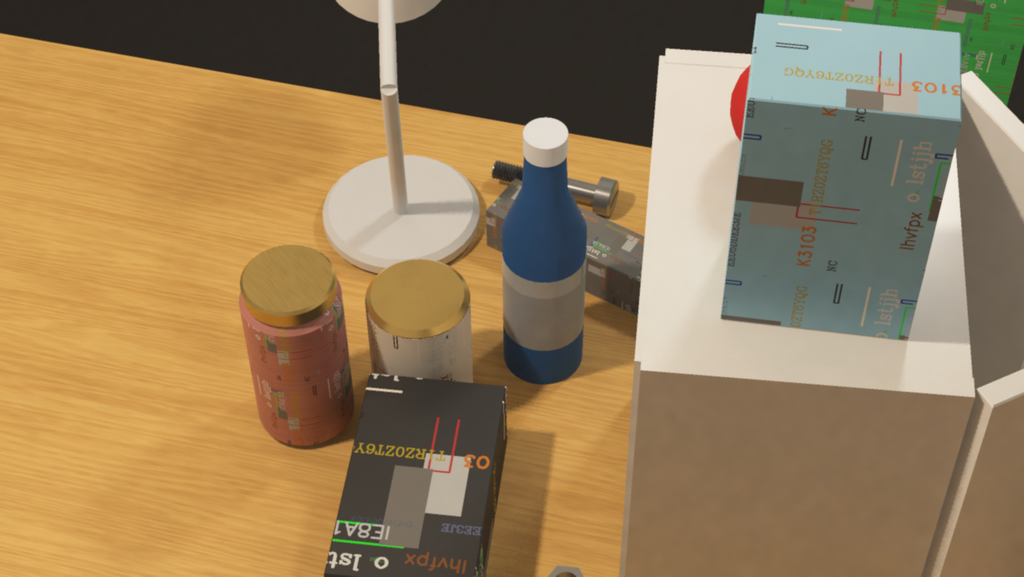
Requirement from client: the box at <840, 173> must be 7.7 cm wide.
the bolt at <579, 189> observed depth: 146.8 cm.
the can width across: 7.2 cm.
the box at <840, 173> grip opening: 9.9 cm.
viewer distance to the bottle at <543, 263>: 126.2 cm.
